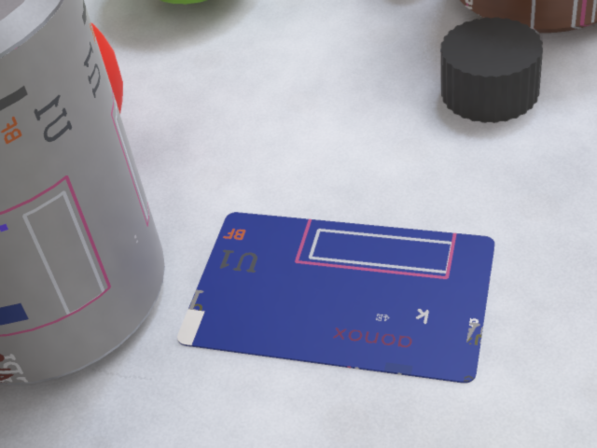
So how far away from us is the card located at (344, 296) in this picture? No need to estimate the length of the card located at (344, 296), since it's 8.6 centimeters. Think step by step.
Physical size = 8.6 cm (from the question)
Edges: (202, 273), (485, 311)
Size in pixels = √((485 − 202)² + (311 − 273)²) = 286 px
Focal length ≈ 970 px
Distance from the camera = focal length × physical size / size in pixels = 970 × 8.6 / 286 = 29.2 cm
